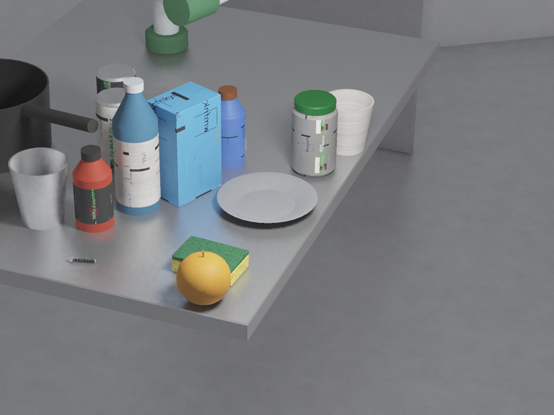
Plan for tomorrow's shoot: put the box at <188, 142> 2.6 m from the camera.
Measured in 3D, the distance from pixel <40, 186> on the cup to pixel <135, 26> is 0.8 m.
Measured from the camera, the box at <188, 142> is 2.3 m away.
